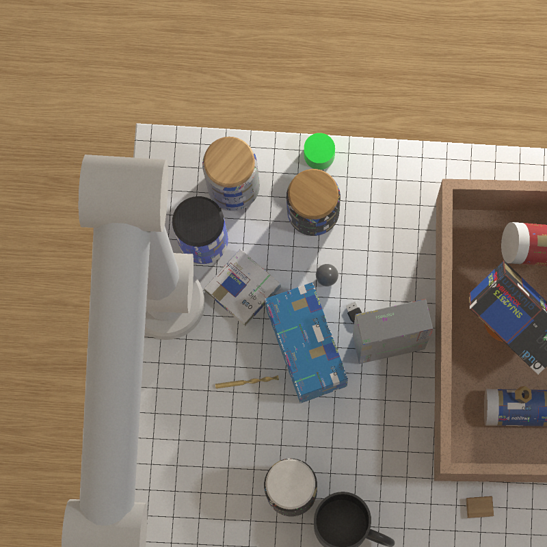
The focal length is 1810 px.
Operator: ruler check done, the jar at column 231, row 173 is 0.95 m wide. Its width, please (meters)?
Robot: That 0.95 m doesn't fit this picture. I'd estimate 0.07 m.
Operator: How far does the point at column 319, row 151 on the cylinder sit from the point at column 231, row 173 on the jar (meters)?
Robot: Approx. 0.16 m
